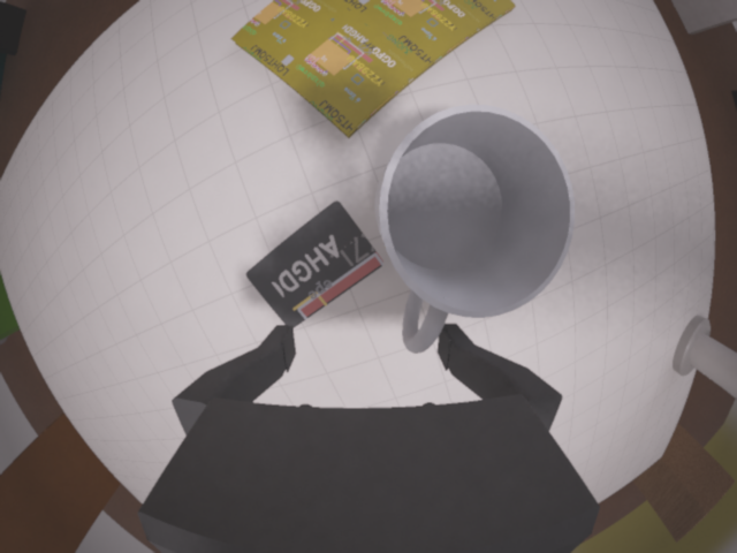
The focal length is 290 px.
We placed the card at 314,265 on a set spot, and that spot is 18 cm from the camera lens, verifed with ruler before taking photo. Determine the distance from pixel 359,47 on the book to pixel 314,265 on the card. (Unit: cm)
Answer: 14.1 cm
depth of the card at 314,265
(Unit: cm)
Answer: 18 cm
